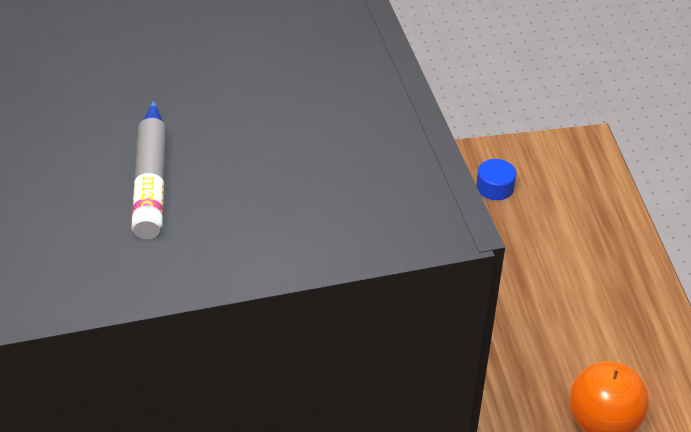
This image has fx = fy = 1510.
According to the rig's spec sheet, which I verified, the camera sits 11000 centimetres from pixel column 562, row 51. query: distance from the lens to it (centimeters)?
Roughly 303.1 centimetres. The 11000 centimetres figure must have the wrong number or unit.
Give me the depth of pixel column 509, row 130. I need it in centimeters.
Approximately 285.9 centimetres
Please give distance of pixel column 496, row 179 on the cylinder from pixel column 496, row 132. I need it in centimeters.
Approximately 149.8 centimetres
